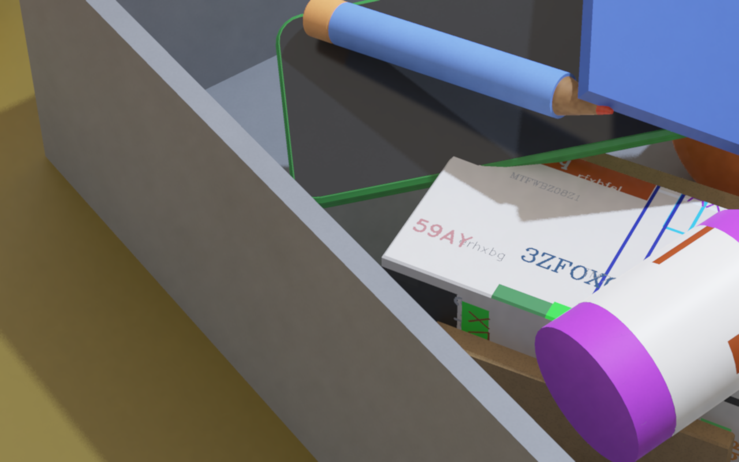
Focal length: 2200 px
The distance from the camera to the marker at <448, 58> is 76.1 centimeters.
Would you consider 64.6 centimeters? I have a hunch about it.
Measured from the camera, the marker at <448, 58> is 76.1 centimeters away.
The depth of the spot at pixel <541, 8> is 79.3 centimeters.
